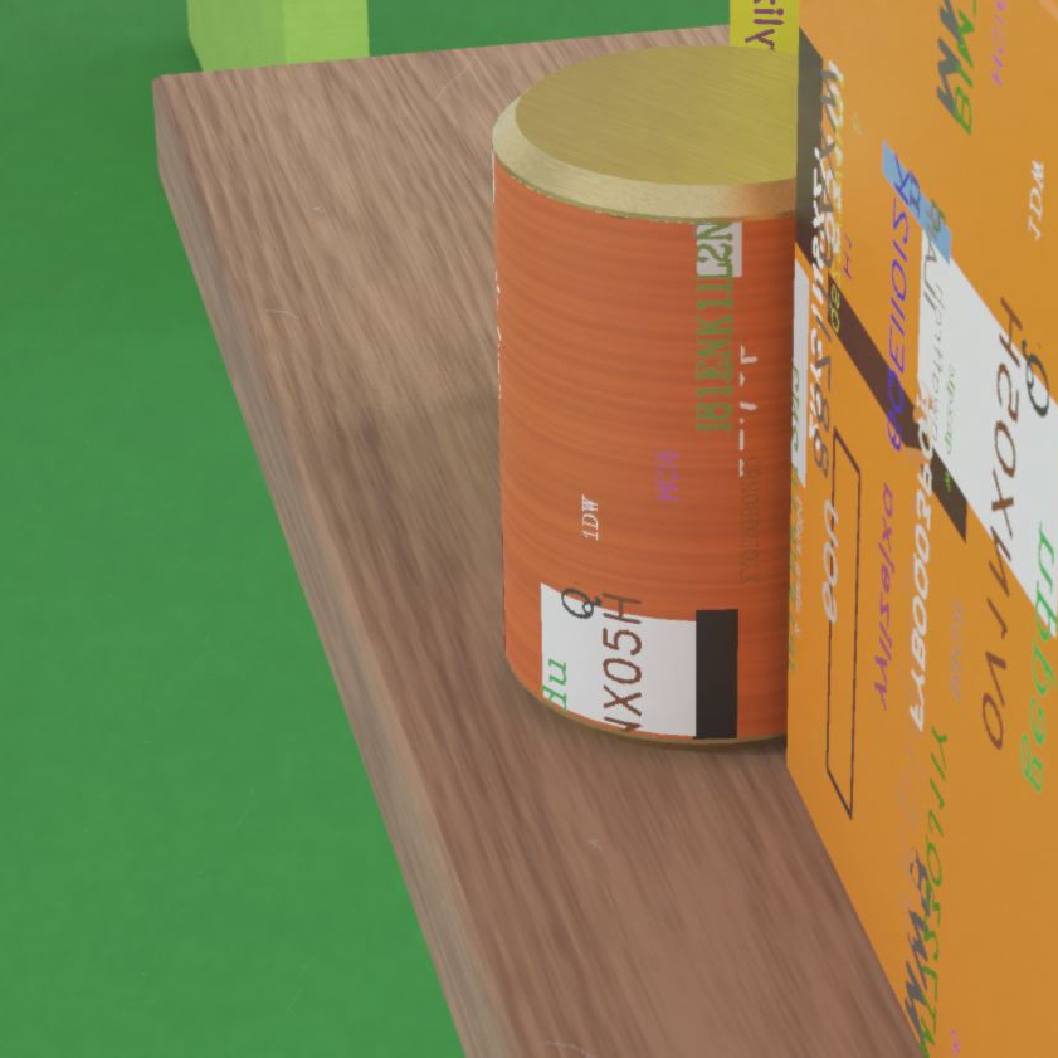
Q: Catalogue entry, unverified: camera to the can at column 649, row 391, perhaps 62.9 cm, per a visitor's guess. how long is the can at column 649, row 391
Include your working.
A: Depth ~ 66.2 cm
Opposite edges: (634, 744), (646, 49)
Size in the image = sqrt((646 - 634)**2 + (744 - 49)**2) = 695 px
Focal length ~ 3690 px
Real size = depth * size in the image / focal length = 66.2 * 695 / 3690 = 12.5 cm
